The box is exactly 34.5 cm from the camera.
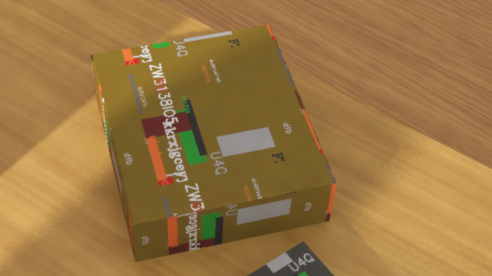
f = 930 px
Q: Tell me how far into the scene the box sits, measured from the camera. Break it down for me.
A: Depth = 34.5 cm (from the question)
So the depth is 34.5 cm.
